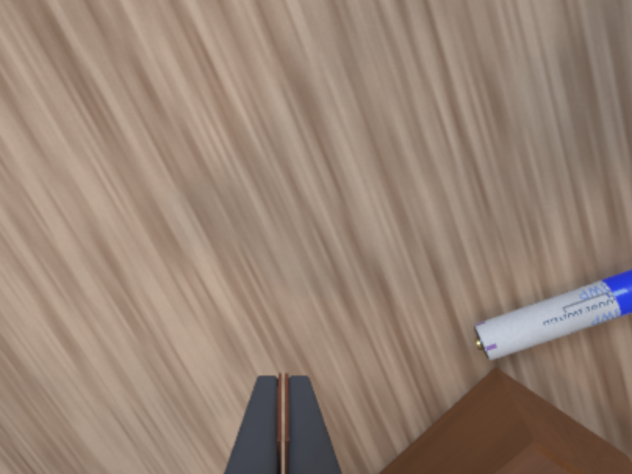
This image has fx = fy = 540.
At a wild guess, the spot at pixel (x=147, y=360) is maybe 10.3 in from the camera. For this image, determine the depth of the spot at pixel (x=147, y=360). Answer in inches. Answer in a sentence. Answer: Along the camera's viewing axis, the spot at pixel (x=147, y=360) is 6.4 in out.
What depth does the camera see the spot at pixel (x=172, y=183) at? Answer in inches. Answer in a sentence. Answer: Along the camera's viewing axis, the spot at pixel (x=172, y=183) is 5.5 in out.
